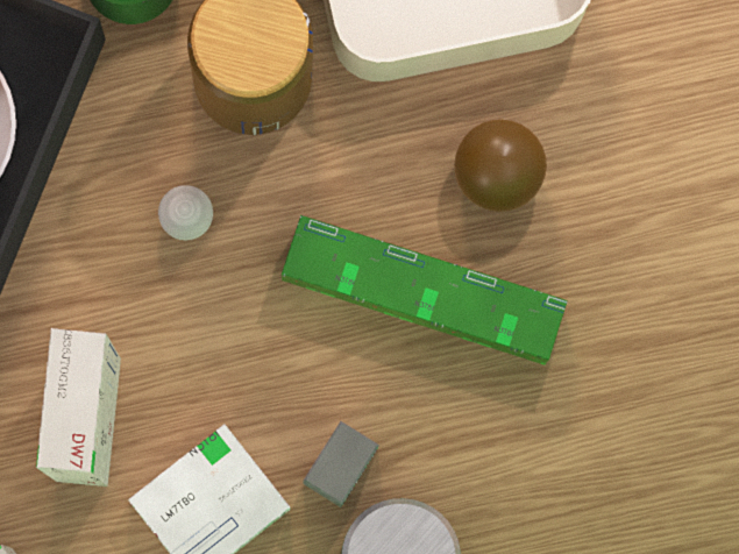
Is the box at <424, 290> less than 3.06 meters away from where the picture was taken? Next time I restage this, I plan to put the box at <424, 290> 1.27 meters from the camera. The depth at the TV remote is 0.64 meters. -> Yes
